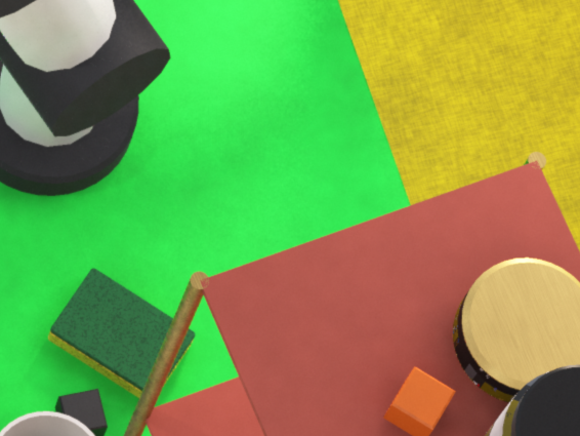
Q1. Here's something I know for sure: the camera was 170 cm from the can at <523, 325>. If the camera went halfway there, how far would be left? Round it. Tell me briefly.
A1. Going by the figure you gave, it's 85 cm.

